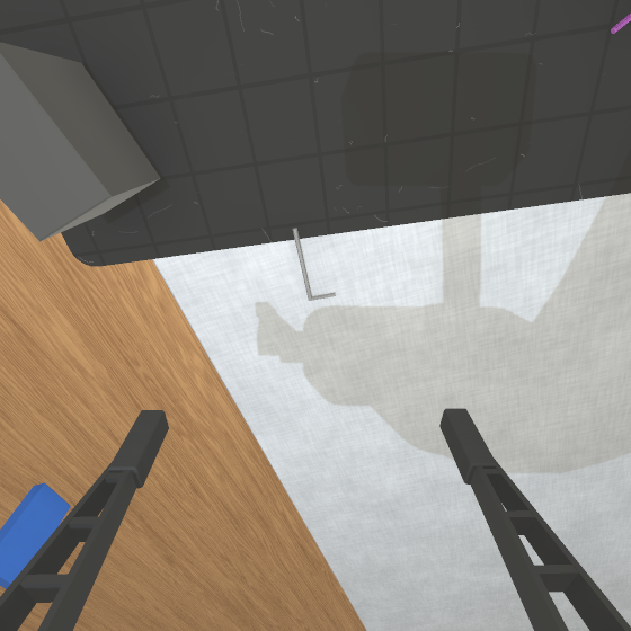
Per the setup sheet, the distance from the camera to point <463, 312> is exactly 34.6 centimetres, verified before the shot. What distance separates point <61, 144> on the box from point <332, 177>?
roughly 18.1 centimetres
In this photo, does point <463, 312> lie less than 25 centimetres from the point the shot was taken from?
nope
